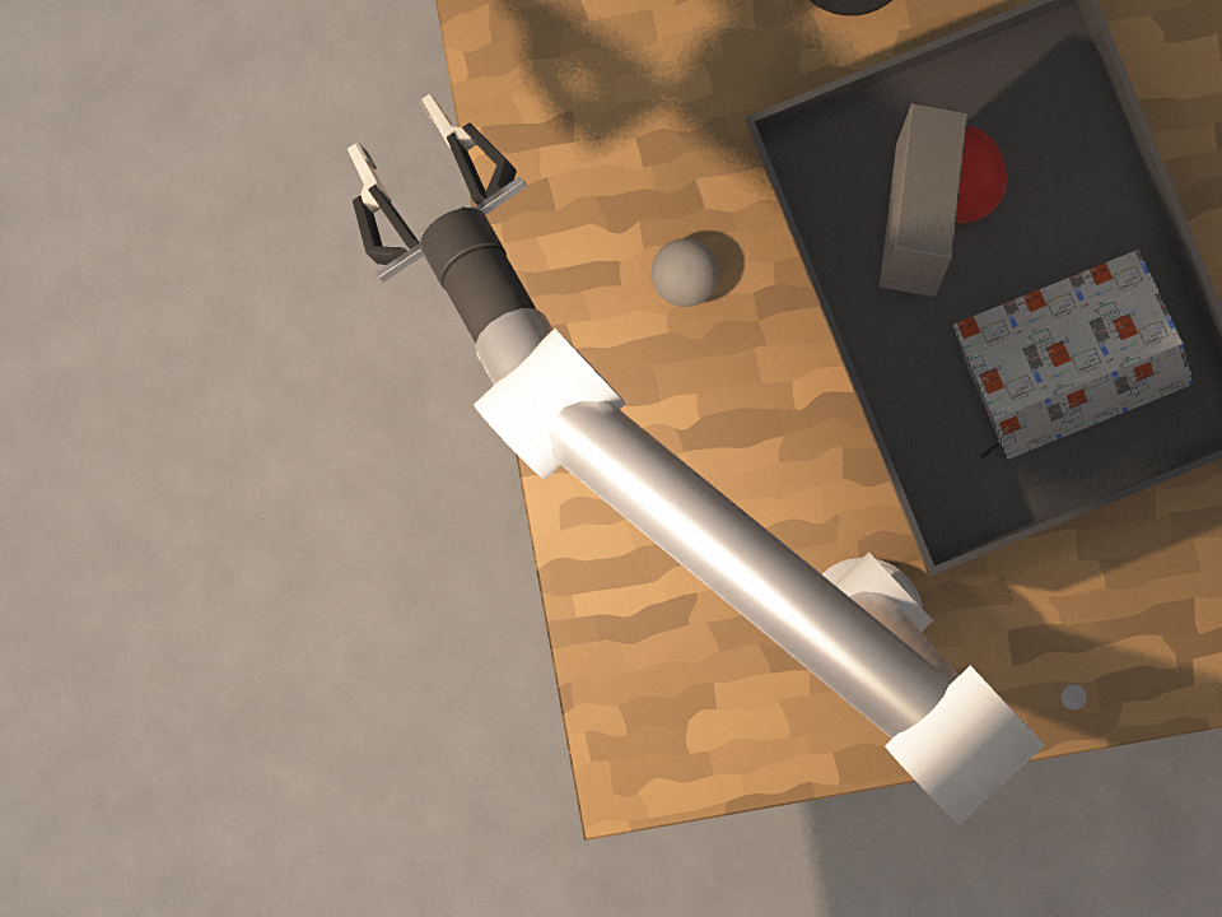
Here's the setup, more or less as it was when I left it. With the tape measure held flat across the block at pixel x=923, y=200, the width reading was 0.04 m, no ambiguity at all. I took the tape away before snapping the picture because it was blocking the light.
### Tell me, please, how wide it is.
0.04 m.

